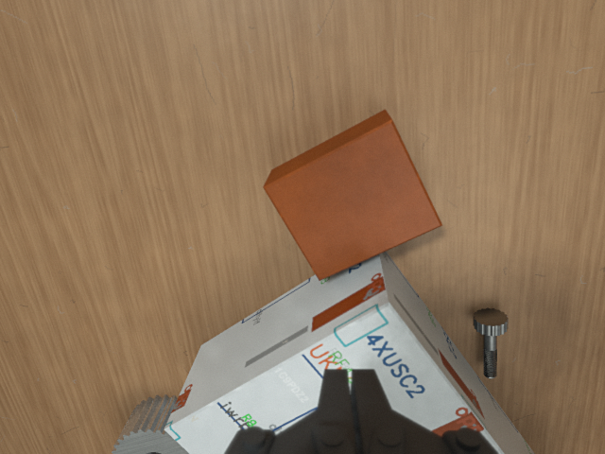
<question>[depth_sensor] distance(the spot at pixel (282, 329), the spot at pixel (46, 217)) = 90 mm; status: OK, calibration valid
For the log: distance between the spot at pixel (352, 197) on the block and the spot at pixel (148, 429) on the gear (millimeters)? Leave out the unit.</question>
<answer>115</answer>
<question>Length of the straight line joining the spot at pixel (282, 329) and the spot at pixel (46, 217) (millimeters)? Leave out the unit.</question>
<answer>90</answer>
